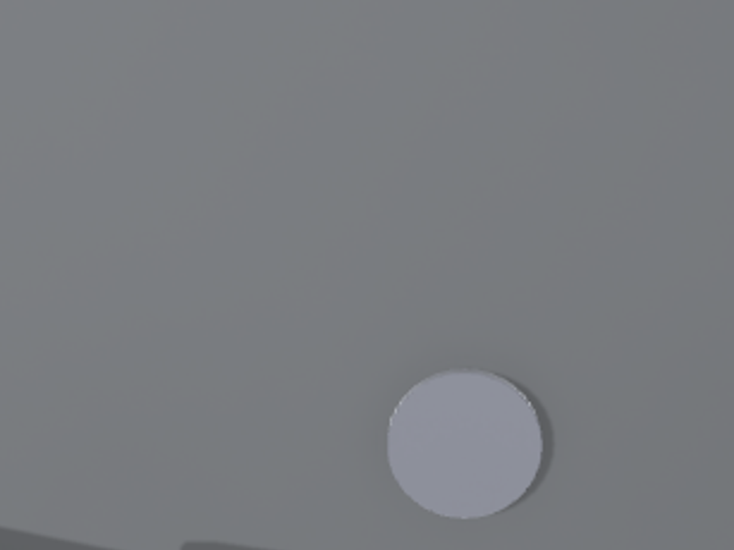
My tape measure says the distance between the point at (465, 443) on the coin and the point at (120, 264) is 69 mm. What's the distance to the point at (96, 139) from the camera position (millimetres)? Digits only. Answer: 198
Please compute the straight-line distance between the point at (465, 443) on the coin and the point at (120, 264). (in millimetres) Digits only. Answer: 69
